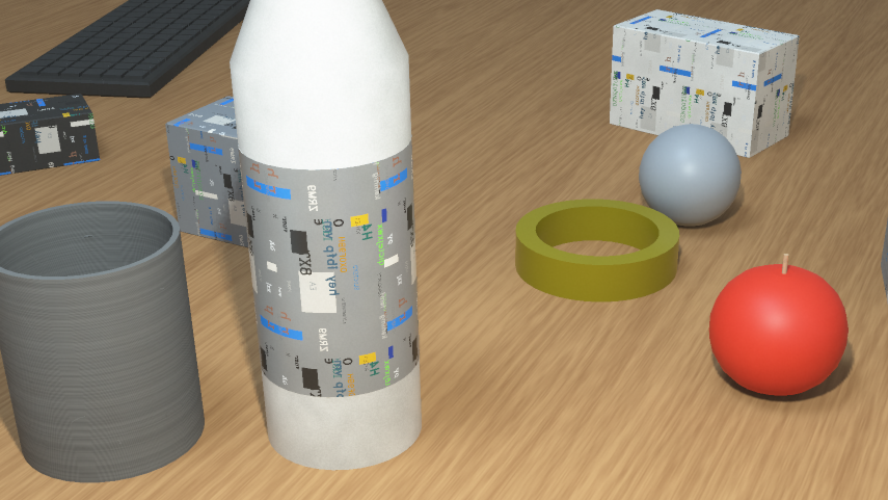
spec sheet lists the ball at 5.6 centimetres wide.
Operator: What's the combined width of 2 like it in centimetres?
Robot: 11.2
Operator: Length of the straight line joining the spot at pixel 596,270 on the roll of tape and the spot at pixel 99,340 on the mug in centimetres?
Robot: 26.1
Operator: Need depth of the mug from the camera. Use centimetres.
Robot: 48.9
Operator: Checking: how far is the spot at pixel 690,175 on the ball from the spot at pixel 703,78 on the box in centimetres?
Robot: 15.8
